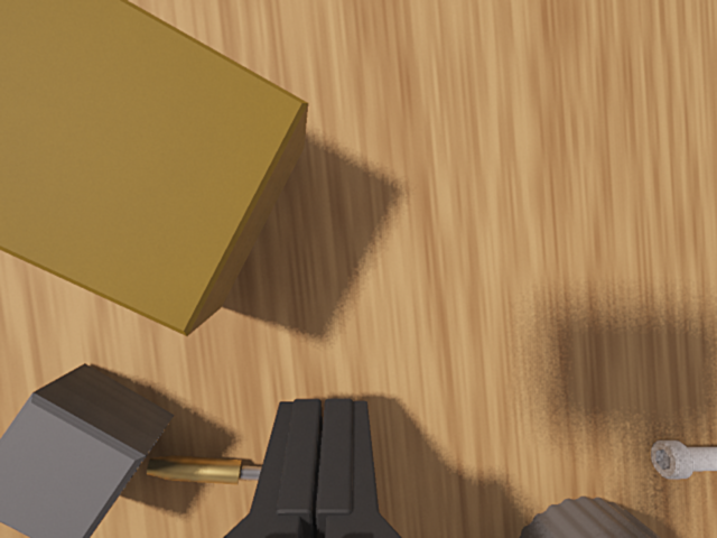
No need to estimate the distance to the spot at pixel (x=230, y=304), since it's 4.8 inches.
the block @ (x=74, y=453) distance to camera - 3.7 inches
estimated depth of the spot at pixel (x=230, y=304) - 4.8 inches
